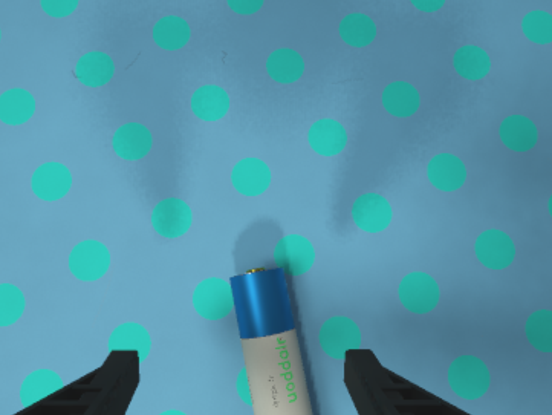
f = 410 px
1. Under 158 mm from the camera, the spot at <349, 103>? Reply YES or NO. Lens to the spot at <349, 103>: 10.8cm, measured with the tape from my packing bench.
YES.
